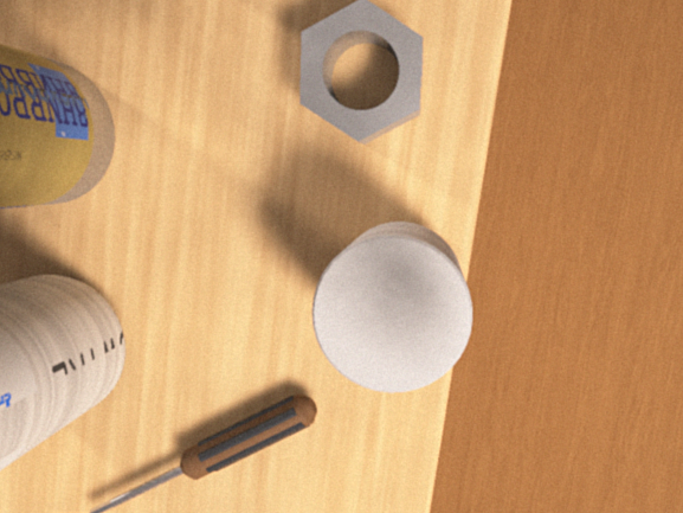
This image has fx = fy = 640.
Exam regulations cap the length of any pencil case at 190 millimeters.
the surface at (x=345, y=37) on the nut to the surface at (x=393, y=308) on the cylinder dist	91 millimeters
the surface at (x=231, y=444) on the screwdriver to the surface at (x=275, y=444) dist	19 millimeters
